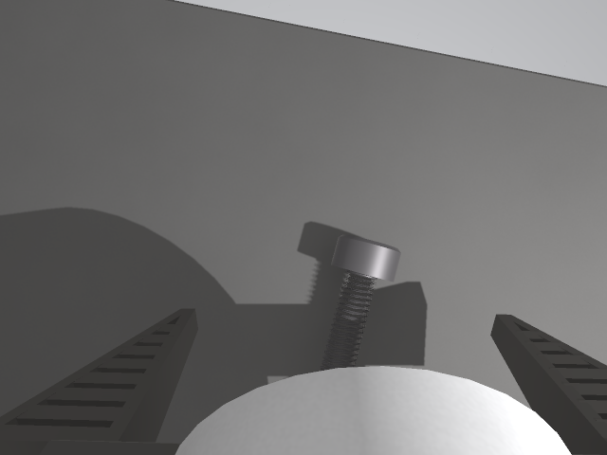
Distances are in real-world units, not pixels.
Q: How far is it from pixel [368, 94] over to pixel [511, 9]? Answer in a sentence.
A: The distance from pixel [368, 94] to pixel [511, 9] is 116.2 cm.
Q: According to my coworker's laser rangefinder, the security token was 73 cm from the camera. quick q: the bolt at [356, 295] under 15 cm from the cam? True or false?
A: True
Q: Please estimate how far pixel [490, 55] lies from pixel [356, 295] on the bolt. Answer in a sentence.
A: The segment joining pixel [356, 295] on the bolt and pixel [490, 55] has a length of 112 cm.
